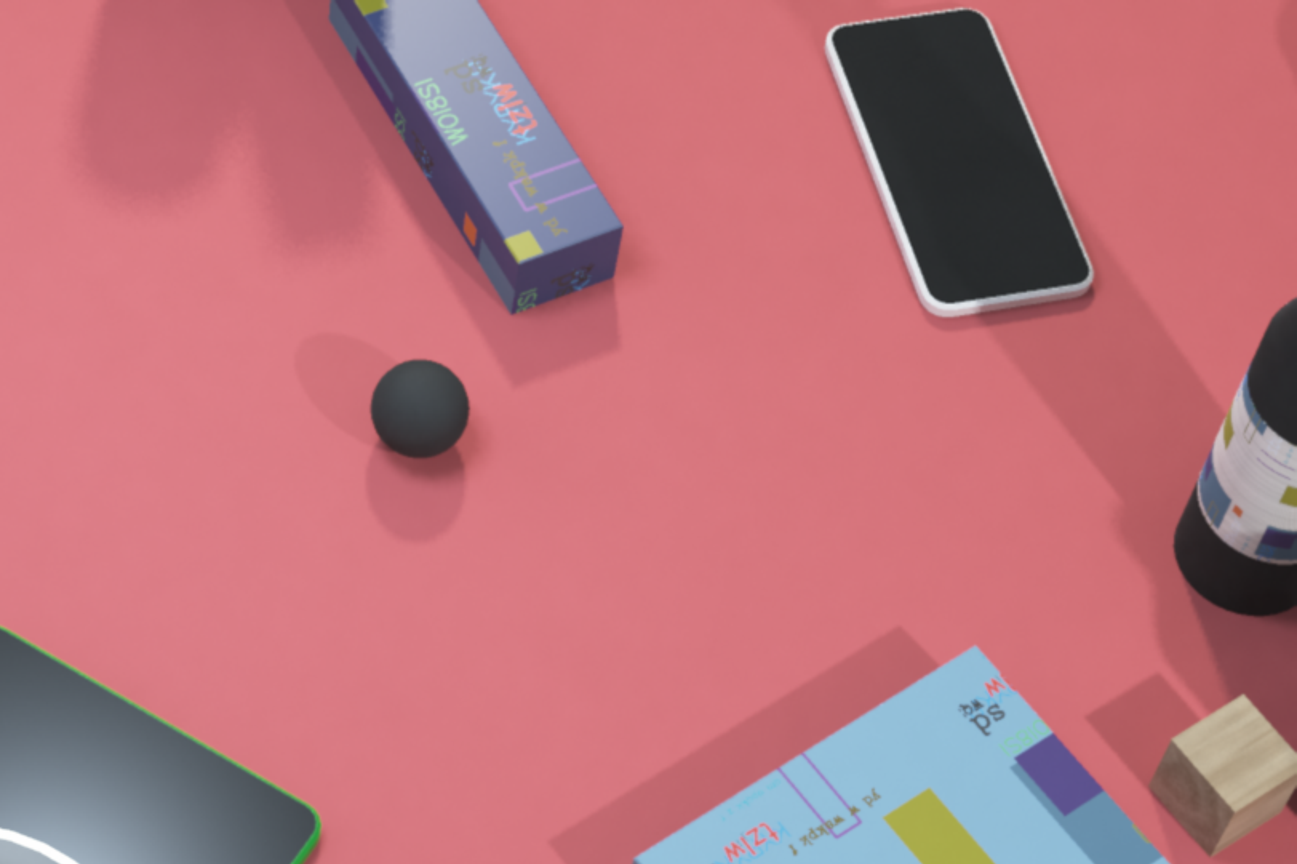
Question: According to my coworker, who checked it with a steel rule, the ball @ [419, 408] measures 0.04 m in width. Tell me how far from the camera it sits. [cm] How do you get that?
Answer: Actual size ≈ 4.0 cm (given)
Endpoints: (385, 374), (455, 444)
Size in the image = √((455 − 385)² + (444 − 374)²) = 99 px
Focal length ≈ 3520 px
Distance = focal length × actual size / size in the image = 3520 × 4.0 / 99 = 142.2 cm
